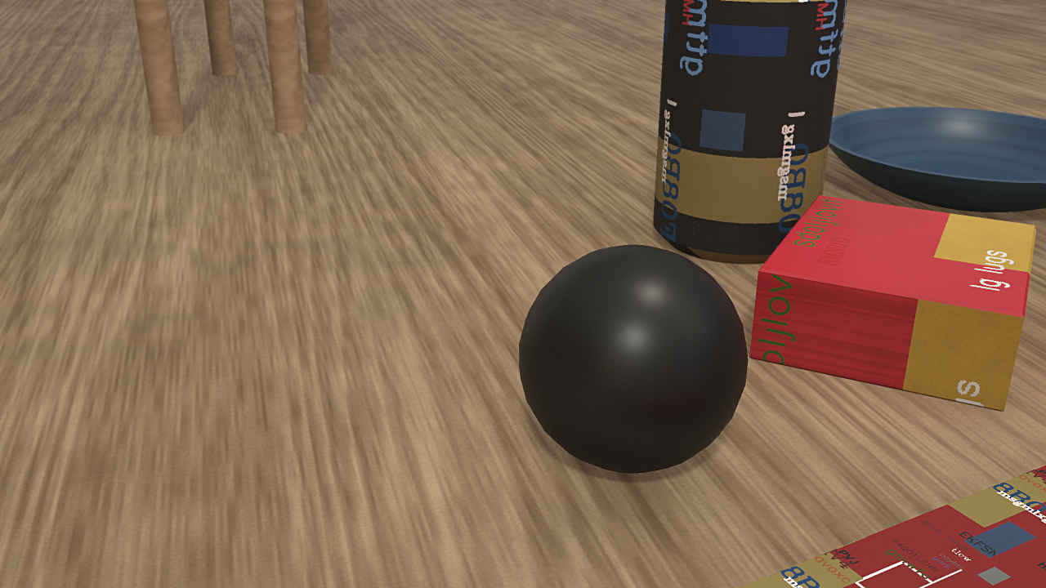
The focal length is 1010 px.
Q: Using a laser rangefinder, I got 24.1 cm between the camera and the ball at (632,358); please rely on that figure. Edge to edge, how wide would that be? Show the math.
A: Depth = 24.1 cm (given)
Edge pixels: (519, 359), (747, 359)
Span in pixels = 747 − 519 = 228 px
Physical span = depth × span in pixels ÷ focal length = 24.1 × 228 ÷ 1010 = 5.4 cm
